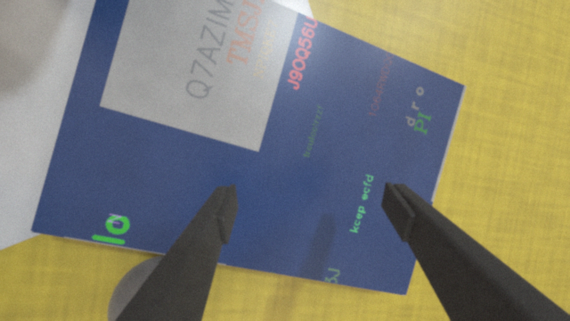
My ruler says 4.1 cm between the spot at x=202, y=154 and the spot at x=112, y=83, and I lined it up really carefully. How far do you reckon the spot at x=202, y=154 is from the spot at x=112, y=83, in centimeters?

4.1 cm

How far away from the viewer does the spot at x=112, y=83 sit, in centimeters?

Depth: 8.6 cm.

